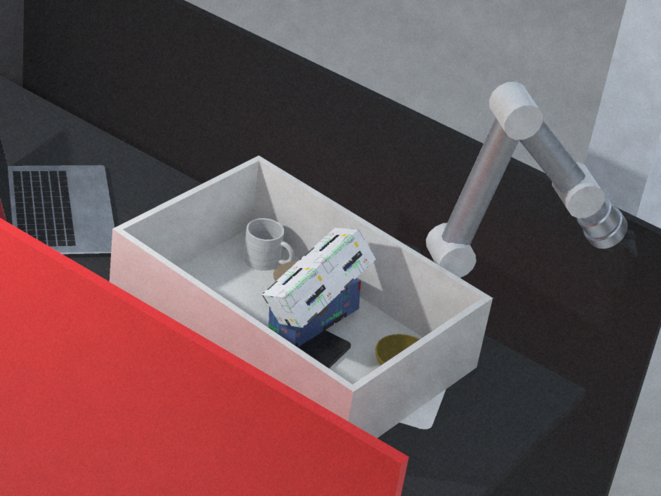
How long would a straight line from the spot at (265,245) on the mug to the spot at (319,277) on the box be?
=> around 0.8 feet
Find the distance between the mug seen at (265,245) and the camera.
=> around 10.9 feet
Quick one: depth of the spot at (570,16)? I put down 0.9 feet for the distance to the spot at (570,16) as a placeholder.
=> around 20 feet
